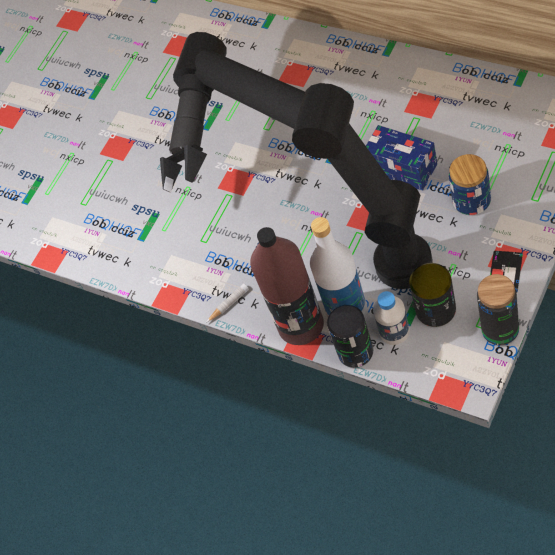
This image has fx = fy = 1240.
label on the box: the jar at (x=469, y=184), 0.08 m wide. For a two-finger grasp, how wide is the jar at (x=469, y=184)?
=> 0.08 m
